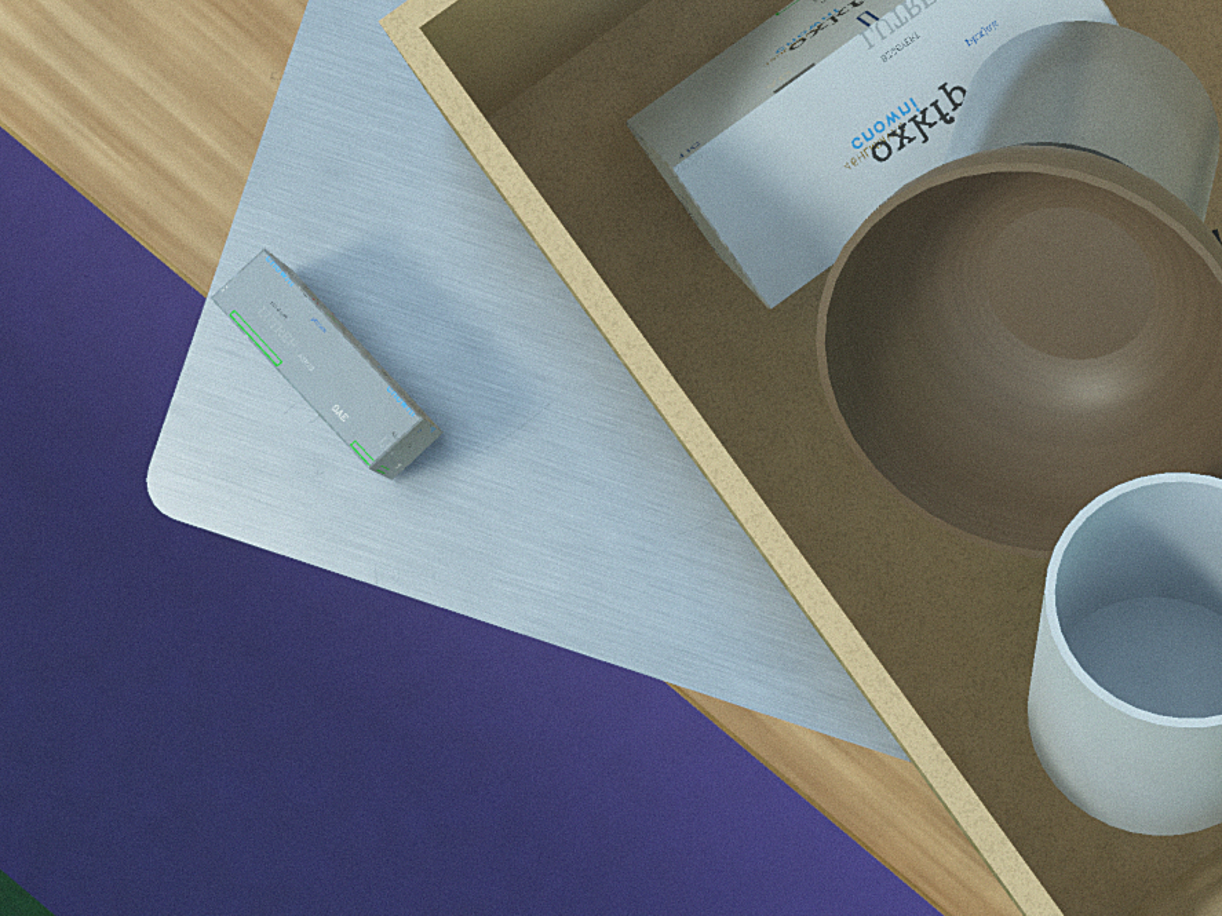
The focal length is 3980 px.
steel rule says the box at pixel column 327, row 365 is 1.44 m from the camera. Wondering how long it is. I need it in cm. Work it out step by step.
Depth ≈ 144.0 cm (given)
Edge pixels: (240, 272), (414, 459)
Span in pixels = √((414 − 240)² + (459 − 272)²) = 255 px
Real span = depth × span in pixels / focal length = 144.0 × 255 / 3980 = 9.2 cm
